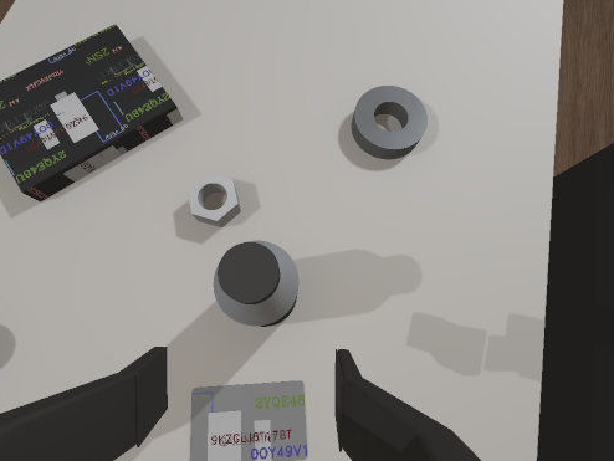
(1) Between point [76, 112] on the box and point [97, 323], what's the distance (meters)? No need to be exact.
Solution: 0.18 m
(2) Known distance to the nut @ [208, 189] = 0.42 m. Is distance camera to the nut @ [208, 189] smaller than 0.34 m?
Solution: No
